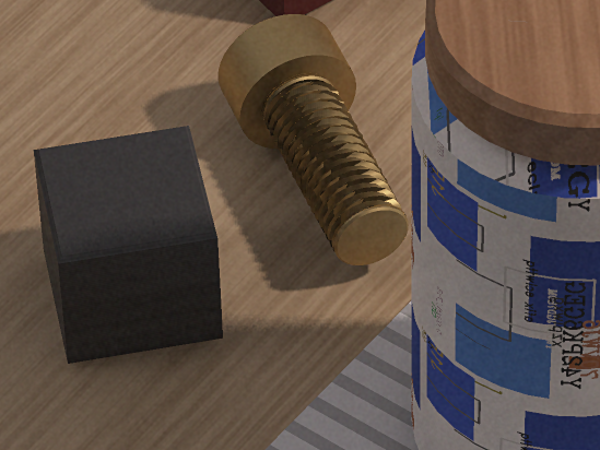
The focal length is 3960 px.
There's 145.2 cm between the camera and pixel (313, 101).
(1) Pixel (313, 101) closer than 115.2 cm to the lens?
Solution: No.
